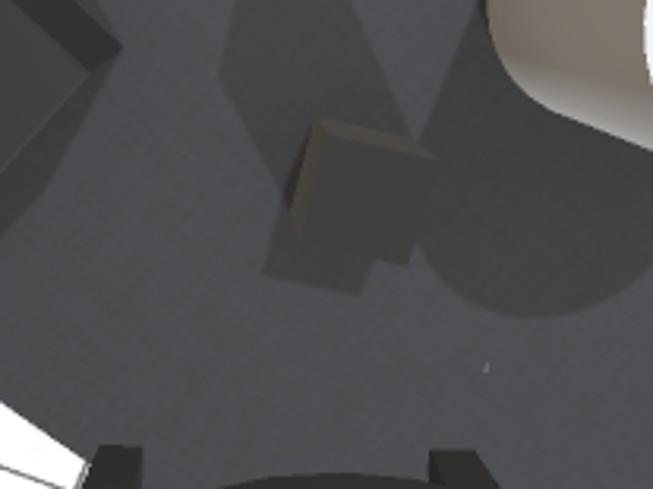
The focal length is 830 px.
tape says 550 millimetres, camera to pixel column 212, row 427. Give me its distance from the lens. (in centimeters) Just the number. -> 55
